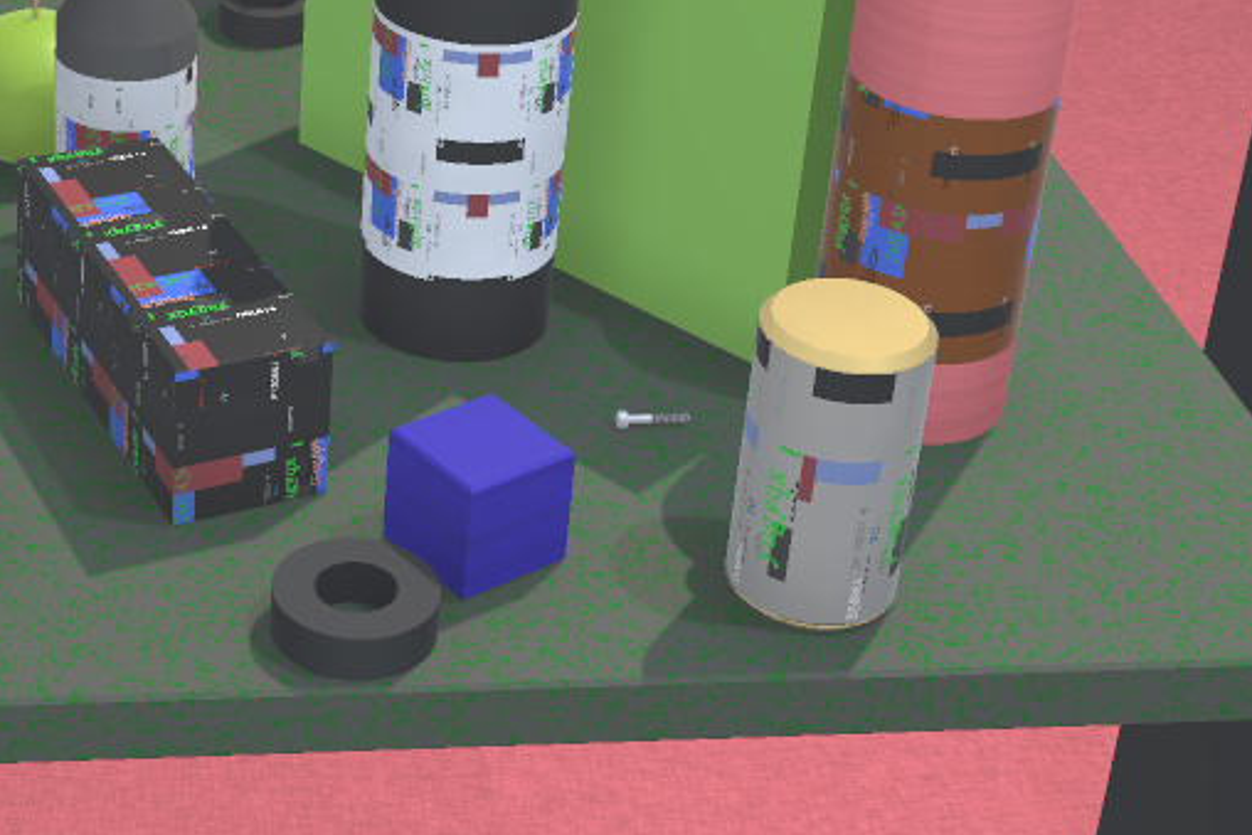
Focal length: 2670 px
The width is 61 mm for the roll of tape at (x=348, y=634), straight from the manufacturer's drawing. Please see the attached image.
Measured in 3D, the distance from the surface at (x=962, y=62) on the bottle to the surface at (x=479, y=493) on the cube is 260 mm.
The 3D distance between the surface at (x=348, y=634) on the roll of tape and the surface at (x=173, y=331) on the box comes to 150 mm.
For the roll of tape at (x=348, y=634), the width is 61 mm.
